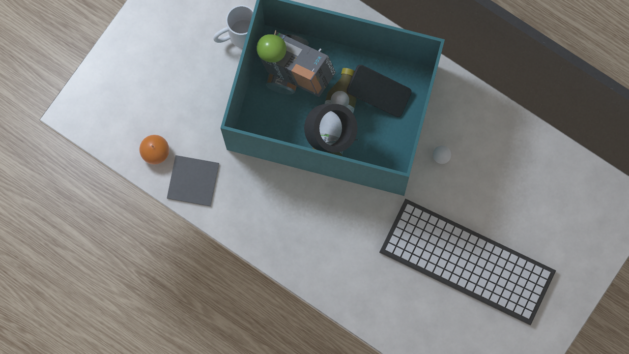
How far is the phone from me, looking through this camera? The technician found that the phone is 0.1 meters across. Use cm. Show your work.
Physical size = 10.0 cm (your figure)
Opposite edges: (372, 104), (385, 77)
Size in the image = √((385 - 372)² + (104 - 77)²) = 30 px
Focal length ≈ 1660 px
Distance from the camera = focal length · physical size / size in the image = 1660 · 10.0 / 30 = 553.3 cm
